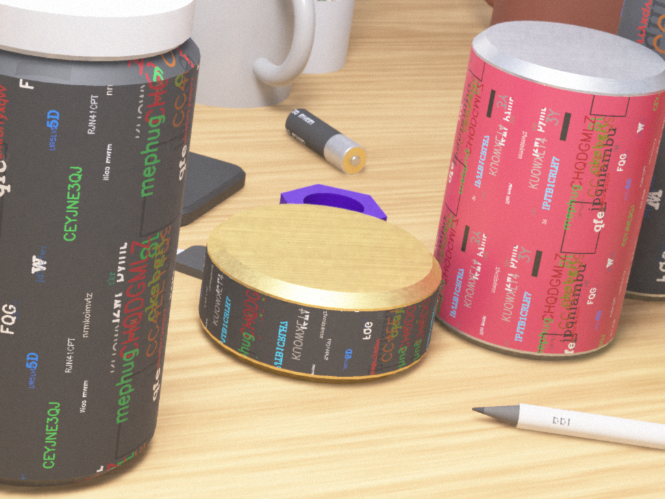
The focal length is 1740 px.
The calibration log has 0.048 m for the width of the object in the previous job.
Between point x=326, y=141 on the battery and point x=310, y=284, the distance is 0.216 m.
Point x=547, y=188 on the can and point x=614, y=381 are 0.079 m apart.
